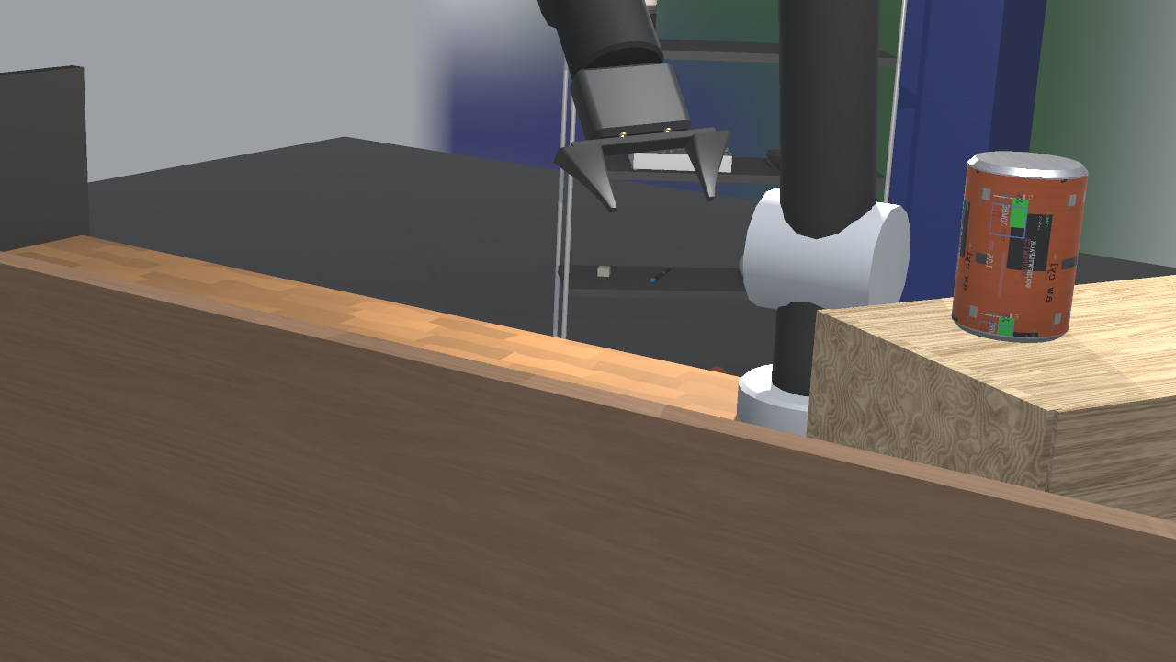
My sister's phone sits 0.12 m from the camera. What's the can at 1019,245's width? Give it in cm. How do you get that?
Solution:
Distance ~ 106.7 cm
Endpoints: (959, 239), (1077, 254)
Span in the image = sqrt((1077 - 959)**2 + (254 - 239)**2) = 119 px
Focal length ~ 1700 px
Real span = distance * span in the image / focal length = 106.7 * 119 / 1700 = 7.5 cm
